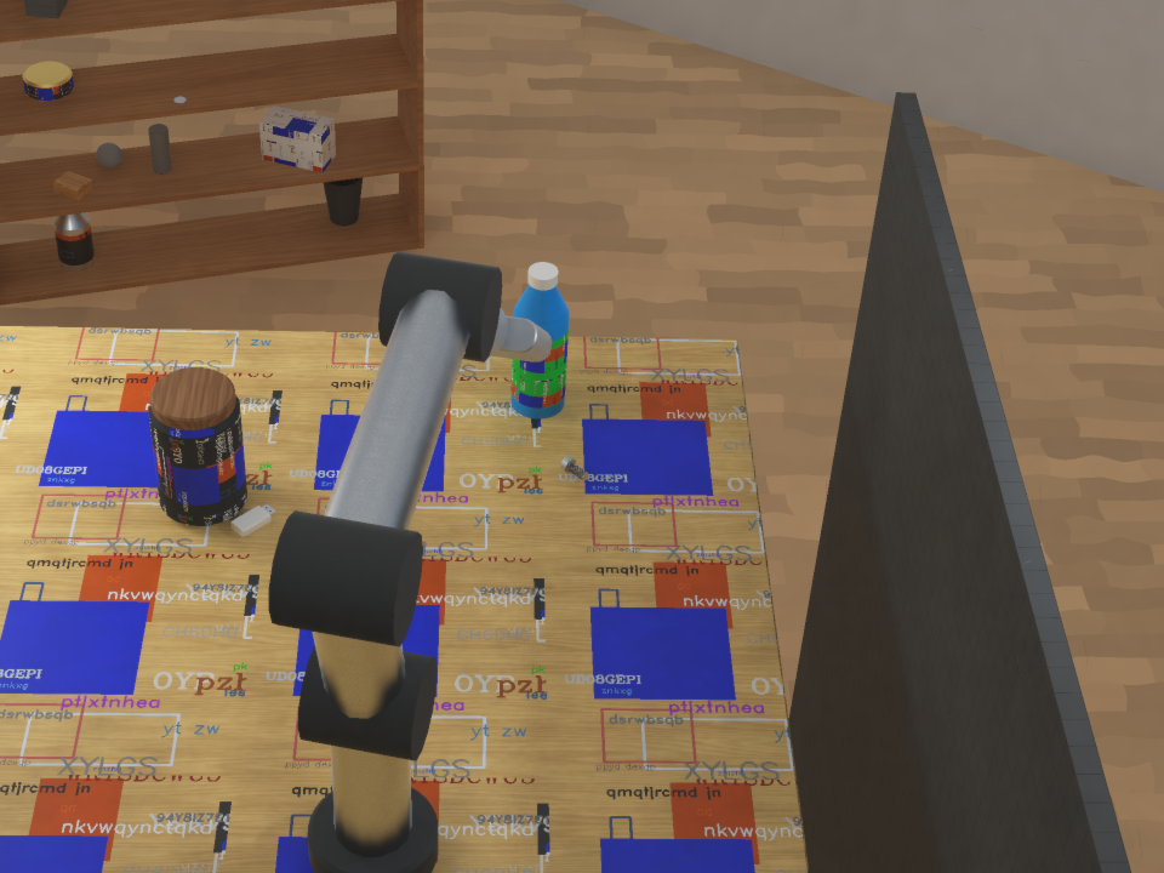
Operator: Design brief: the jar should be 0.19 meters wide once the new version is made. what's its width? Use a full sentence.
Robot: The width of the jar is 0.08 meters.
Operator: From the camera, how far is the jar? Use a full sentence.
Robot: The jar is at a depth of 1.94 meters.
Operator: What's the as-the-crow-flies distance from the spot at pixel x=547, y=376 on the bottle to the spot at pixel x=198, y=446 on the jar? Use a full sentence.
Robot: The 3D distance between the spot at pixel x=547, y=376 on the bottle and the spot at pixel x=198, y=446 on the jar comes to 0.38 meters.
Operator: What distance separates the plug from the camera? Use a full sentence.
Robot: Measured from the camera, the plug is 2.01 meters away.
